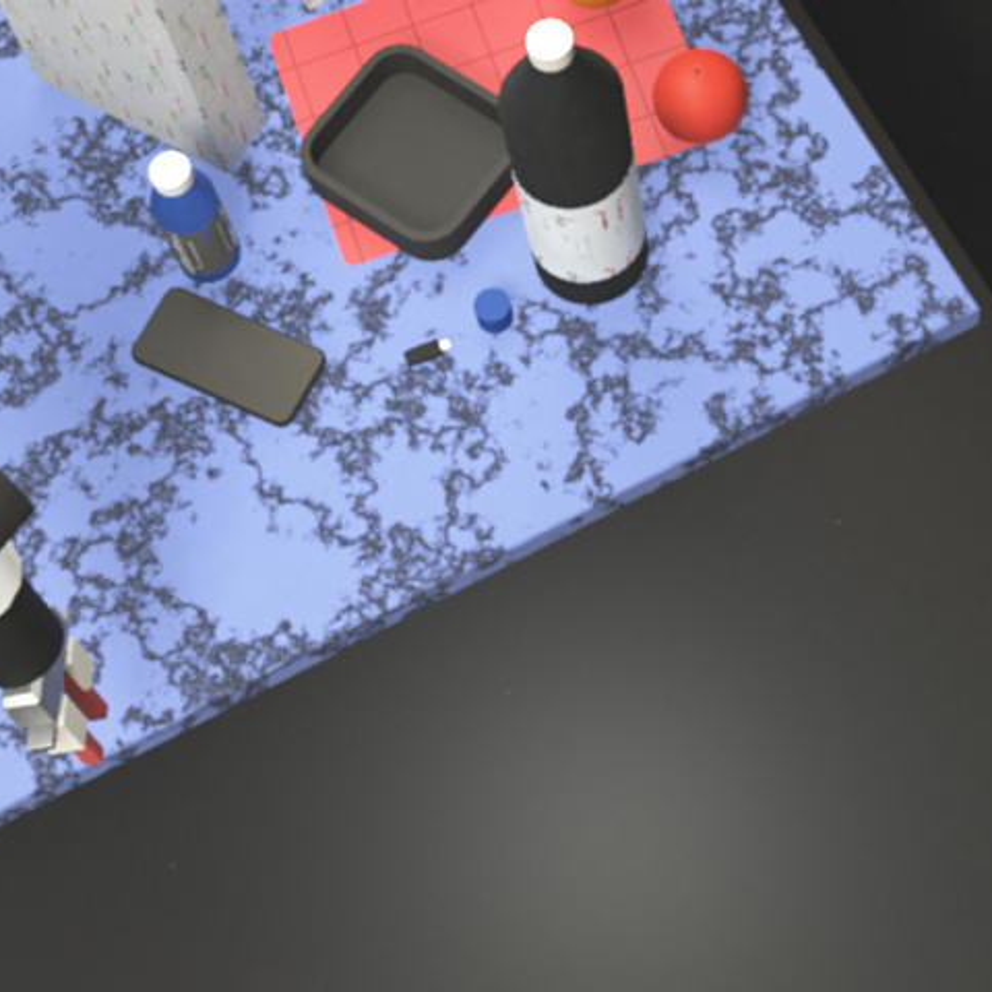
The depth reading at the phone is 6.9 feet.
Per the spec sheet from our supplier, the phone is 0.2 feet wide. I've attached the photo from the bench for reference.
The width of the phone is 0.2 feet.
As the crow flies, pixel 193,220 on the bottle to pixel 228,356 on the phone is 0.3 feet.
